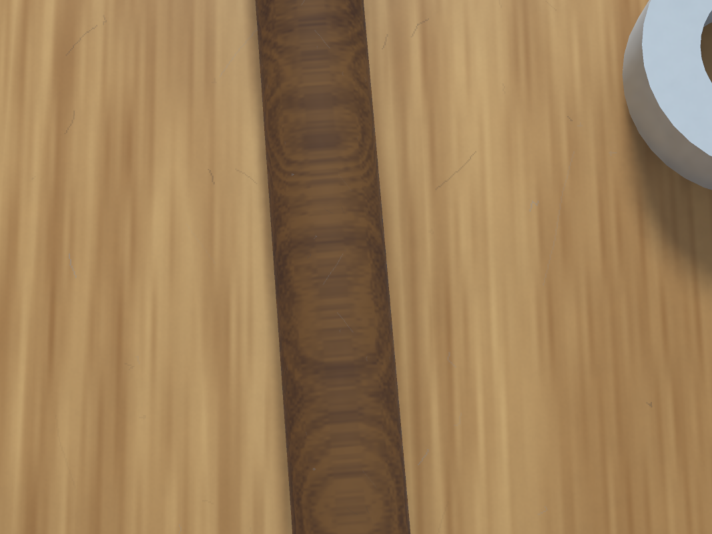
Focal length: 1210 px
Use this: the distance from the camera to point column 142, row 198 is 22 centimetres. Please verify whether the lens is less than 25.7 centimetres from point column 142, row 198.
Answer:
Yes.
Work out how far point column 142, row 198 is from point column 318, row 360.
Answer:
Approximately 5 centimetres.
